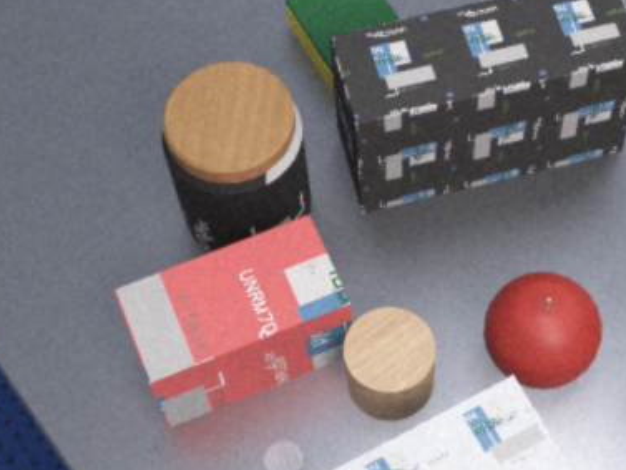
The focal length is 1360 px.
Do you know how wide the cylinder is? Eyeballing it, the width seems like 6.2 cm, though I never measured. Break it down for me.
Depth ≈ 76.6 cm
Opposite edges: (346, 364), (434, 364)
Apparent span = 434 - 346 = 88 px
Physical span = depth * apparent span / focal length = 76.6 * 88 / 1360 = 5.0 cm
